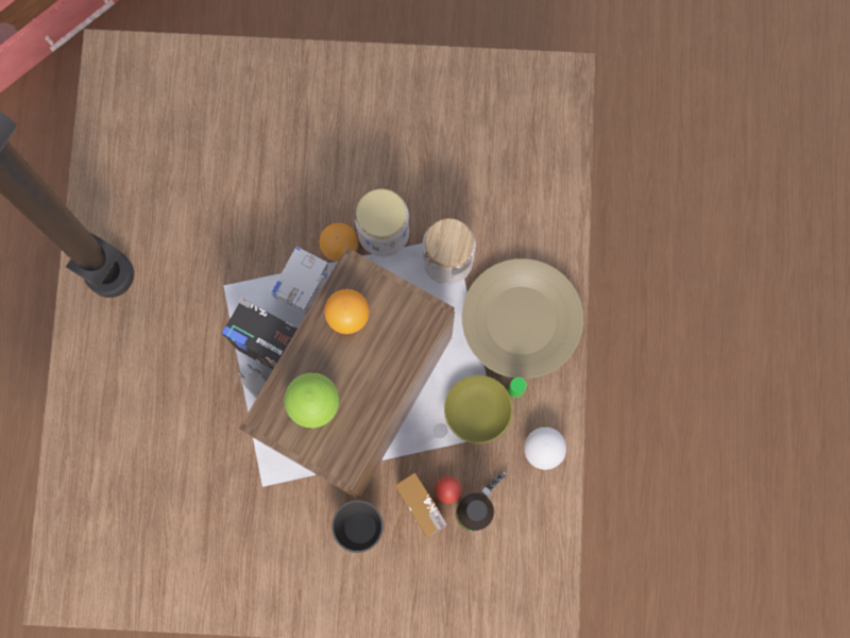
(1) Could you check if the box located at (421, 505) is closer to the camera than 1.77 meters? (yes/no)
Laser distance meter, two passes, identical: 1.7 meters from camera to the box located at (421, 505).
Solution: Yes.
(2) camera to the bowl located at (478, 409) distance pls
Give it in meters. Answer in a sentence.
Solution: The range from the camera to the bowl located at (478, 409) is 1.87 meters.
